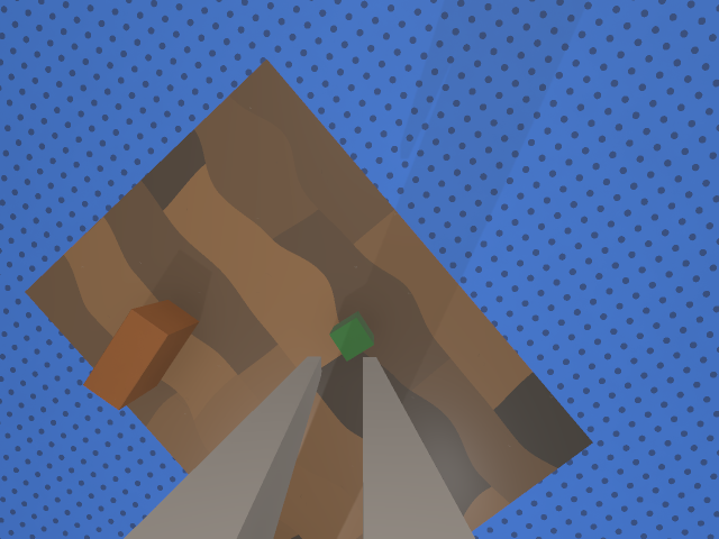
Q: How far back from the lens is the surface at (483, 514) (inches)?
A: 11.3 inches
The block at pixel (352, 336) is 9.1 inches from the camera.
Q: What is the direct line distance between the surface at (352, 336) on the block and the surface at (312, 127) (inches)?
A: 6.4 inches
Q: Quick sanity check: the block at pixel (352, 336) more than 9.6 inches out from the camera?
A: No
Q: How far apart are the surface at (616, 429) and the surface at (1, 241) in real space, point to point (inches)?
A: 20.7 inches
